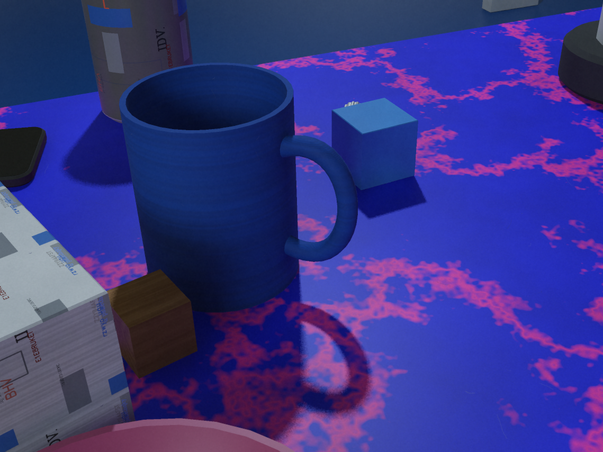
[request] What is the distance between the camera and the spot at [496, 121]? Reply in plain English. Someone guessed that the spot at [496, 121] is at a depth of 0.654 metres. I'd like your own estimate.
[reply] That's 0.545 metres.
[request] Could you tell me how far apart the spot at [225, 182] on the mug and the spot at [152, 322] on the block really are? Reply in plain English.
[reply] Roughly 0.07 metres.
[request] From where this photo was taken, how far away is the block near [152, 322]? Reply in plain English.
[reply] 0.324 metres from the camera.
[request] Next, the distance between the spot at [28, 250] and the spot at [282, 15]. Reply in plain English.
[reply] 3.134 metres or so.
